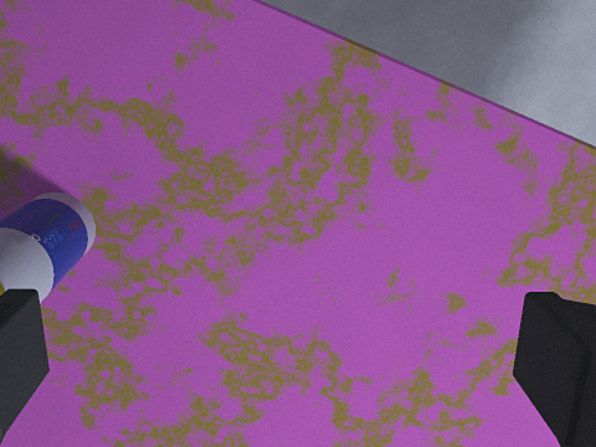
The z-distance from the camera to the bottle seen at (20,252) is 10 inches.
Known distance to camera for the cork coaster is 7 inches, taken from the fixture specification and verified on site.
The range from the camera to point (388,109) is 13 inches.
